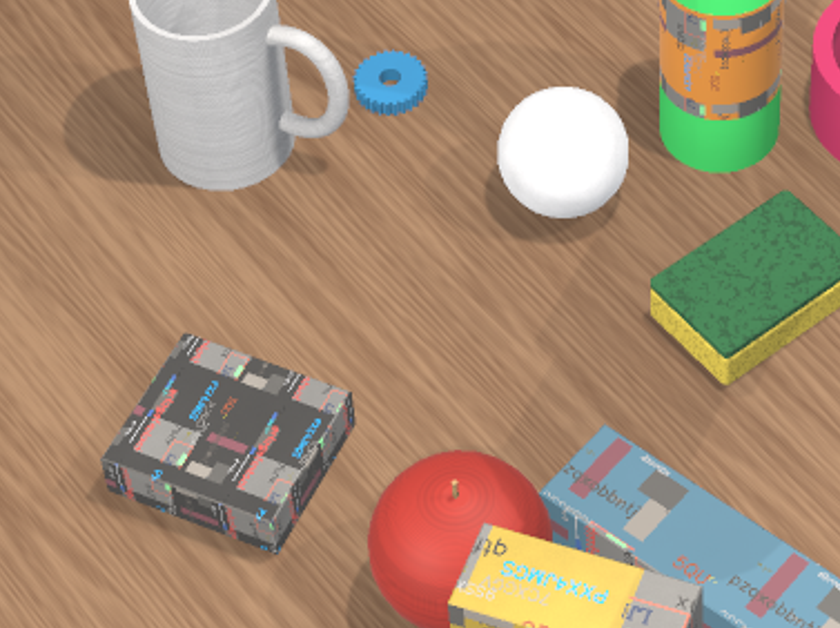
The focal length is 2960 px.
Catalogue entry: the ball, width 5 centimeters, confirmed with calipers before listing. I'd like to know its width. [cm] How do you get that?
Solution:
Physical size = 5.0 cm (given)
No estimate is needed, so the answer is 5.0 cm.
